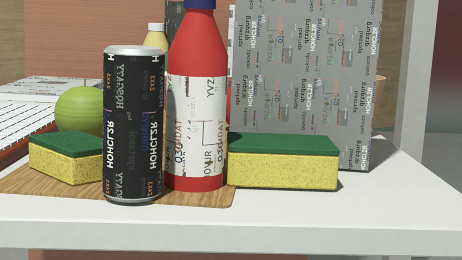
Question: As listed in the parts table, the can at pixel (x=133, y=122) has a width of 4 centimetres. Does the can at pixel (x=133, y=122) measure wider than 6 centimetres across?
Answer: no

